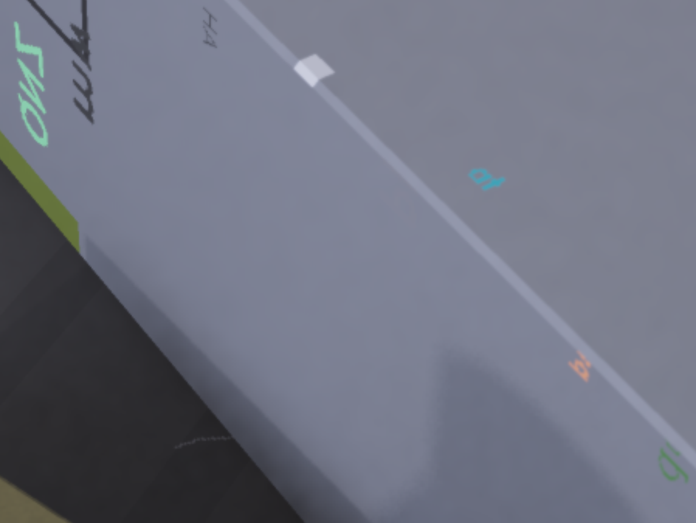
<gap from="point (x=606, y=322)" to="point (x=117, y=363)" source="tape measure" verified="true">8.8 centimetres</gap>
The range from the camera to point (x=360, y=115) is 19.3 centimetres.
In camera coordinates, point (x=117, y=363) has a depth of 25.3 centimetres.
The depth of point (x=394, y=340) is 20.3 centimetres.
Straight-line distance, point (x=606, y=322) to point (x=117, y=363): 8.8 centimetres.
